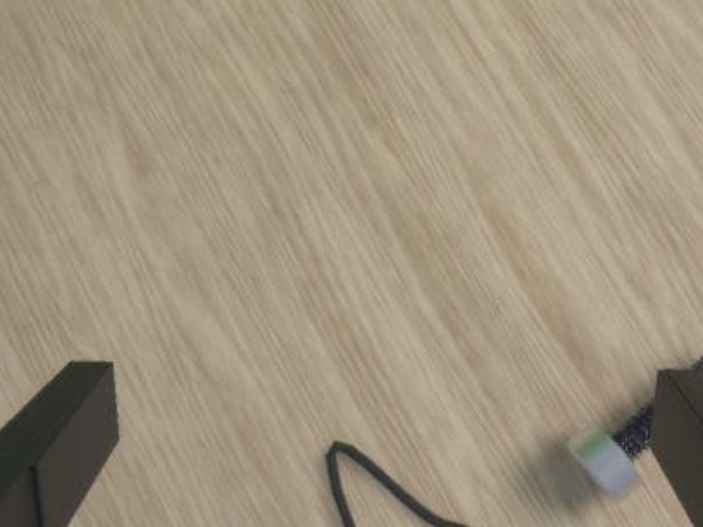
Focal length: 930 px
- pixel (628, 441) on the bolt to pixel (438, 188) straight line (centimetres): 13.1
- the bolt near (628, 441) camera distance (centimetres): 35.1
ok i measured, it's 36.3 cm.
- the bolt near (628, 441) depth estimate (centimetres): 36.3
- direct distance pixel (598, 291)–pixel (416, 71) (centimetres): 12.9
